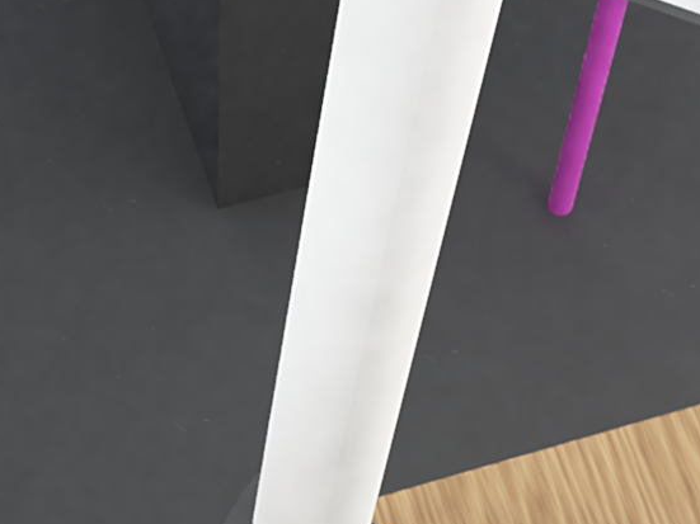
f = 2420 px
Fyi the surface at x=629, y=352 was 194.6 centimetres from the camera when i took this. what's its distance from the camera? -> 194.6 centimetres.
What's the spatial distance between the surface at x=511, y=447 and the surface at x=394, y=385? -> 103.9 centimetres.
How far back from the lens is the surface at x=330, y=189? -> 77.9 centimetres.
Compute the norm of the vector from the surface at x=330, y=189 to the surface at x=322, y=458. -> 15.5 centimetres.
